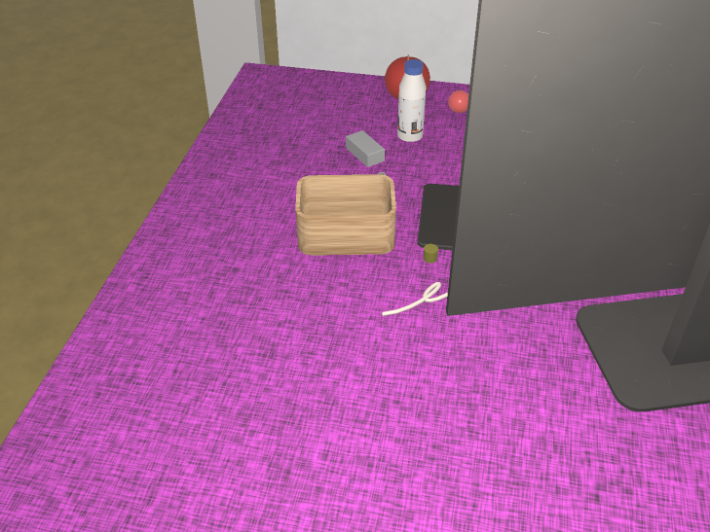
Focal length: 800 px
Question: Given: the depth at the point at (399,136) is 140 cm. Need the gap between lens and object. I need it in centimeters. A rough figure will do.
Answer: 140 cm.

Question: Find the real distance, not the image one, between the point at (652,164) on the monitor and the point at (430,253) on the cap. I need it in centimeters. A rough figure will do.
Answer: 40 cm.

